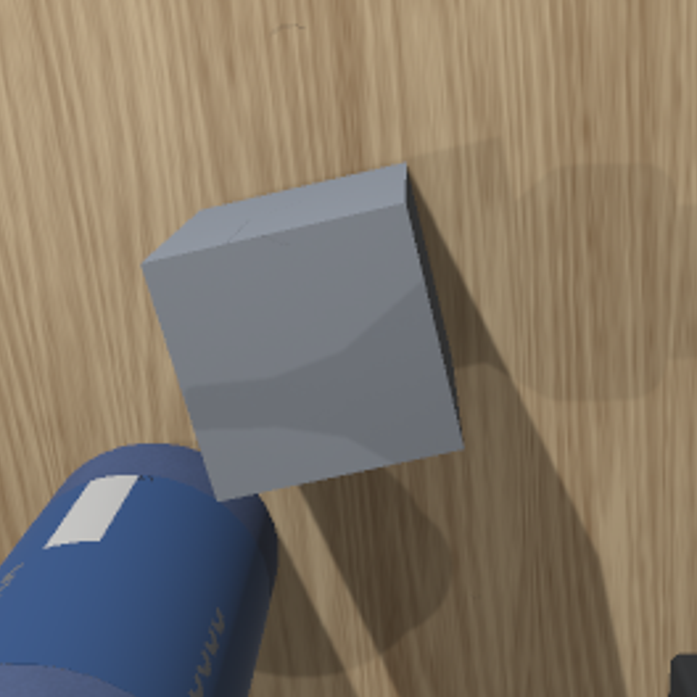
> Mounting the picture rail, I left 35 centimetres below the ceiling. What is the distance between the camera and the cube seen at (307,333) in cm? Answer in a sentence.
Seen from the camera, the cube seen at (307,333) lies at a depth of 15.2 centimetres.
